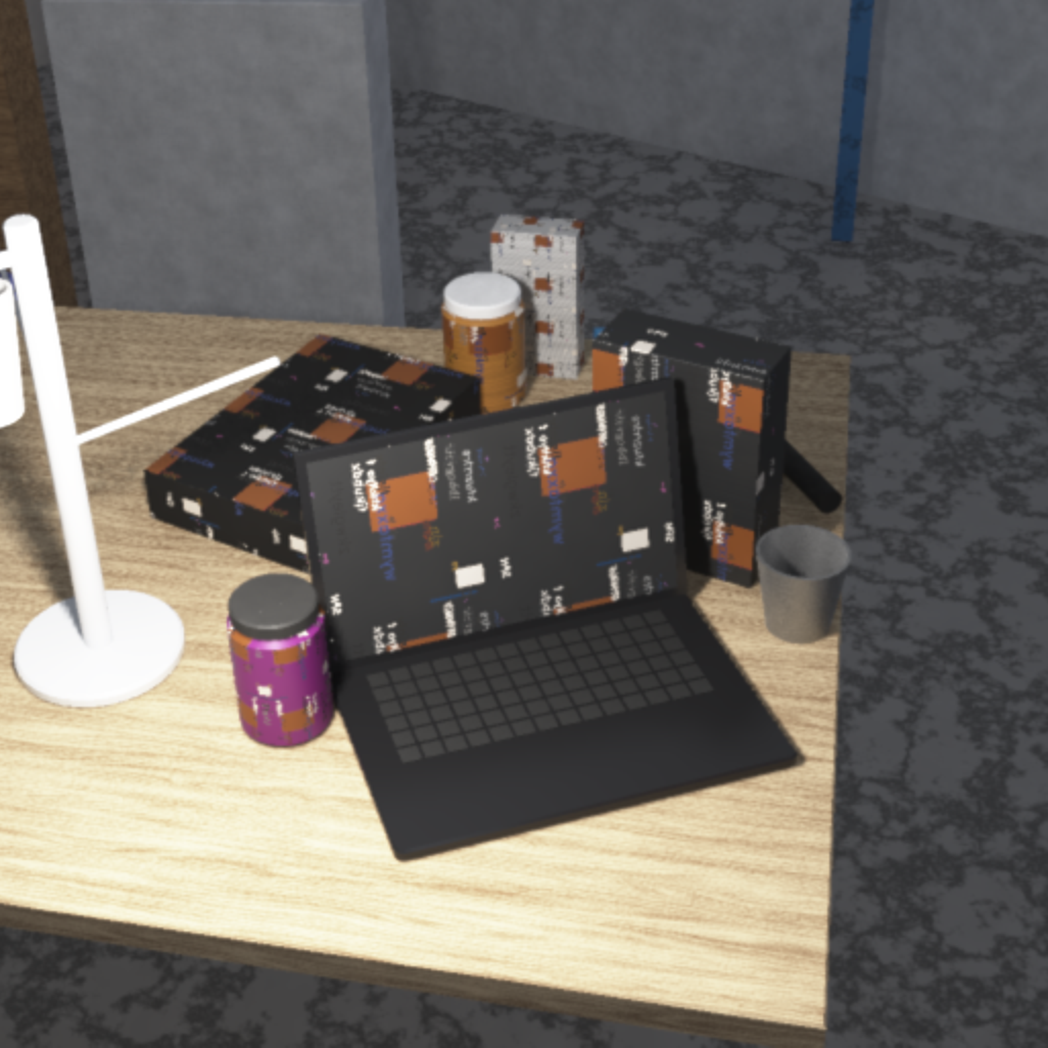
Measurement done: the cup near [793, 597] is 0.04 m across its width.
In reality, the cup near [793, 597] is 0.04 m wide.
